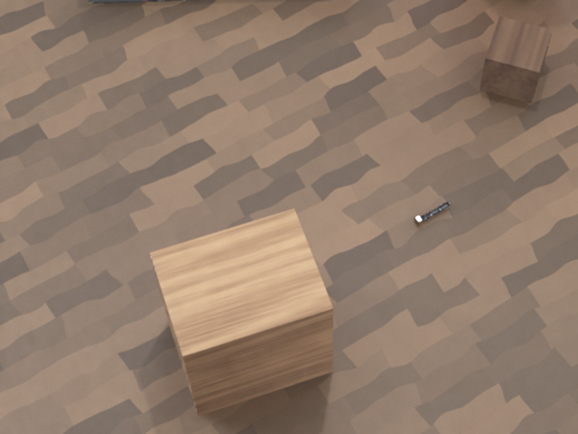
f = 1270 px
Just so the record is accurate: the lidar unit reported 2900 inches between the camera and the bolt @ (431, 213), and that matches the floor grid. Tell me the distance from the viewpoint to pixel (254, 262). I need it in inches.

~20.7 inches

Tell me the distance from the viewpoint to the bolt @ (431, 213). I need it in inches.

I think there's been a mix-up: it looks like 24 inches, not 2900 inches.

